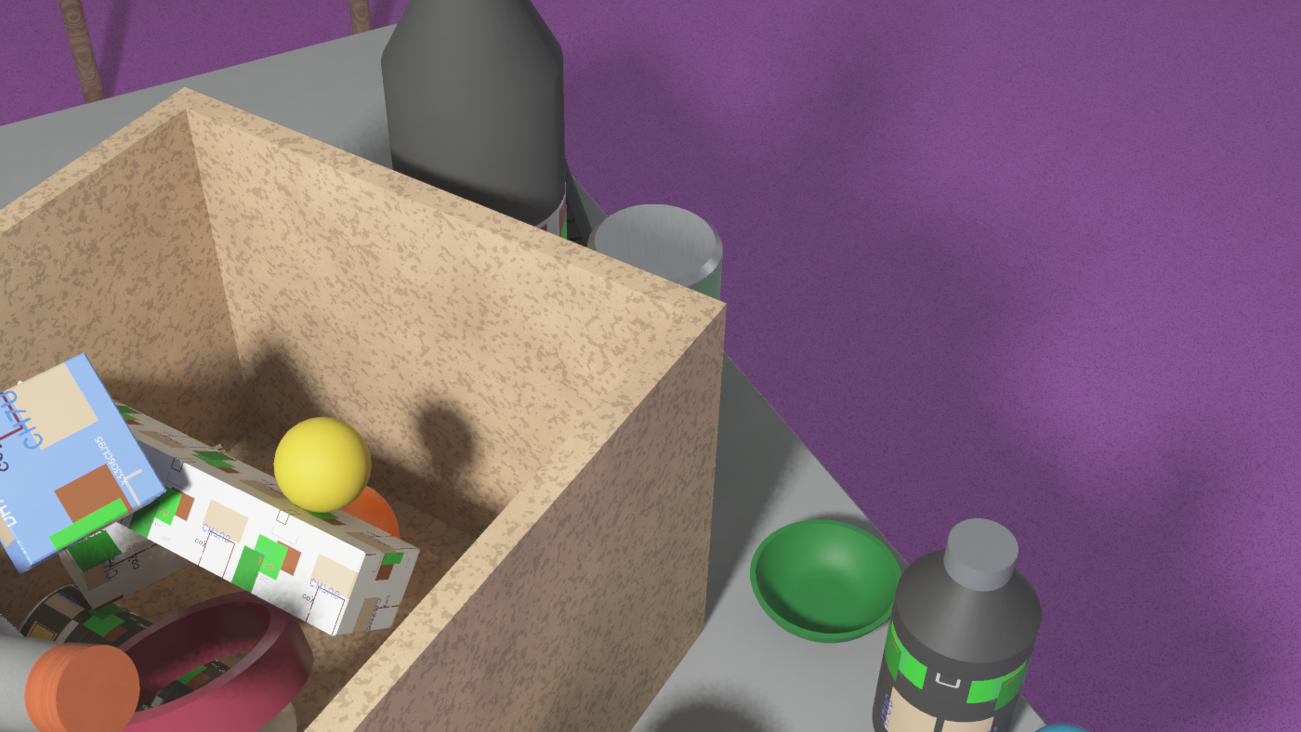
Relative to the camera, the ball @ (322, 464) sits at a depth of 64 cm.
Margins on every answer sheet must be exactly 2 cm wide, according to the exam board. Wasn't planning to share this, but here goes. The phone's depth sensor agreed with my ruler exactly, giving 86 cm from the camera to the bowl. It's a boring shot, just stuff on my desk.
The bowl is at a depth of 86 cm.
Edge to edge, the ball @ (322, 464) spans 4 cm.
